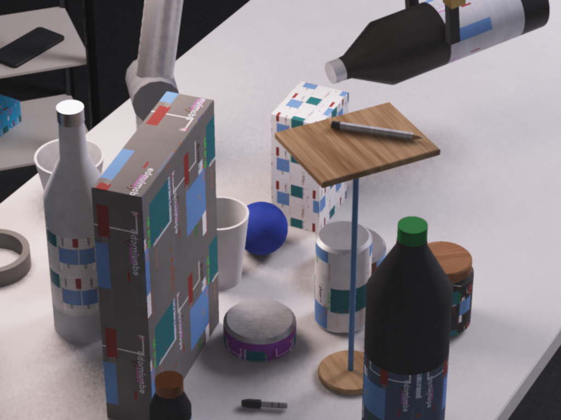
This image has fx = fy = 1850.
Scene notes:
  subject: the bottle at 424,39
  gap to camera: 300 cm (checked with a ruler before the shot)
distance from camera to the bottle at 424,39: 300 cm.
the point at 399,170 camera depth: 311 cm.
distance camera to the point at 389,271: 232 cm.
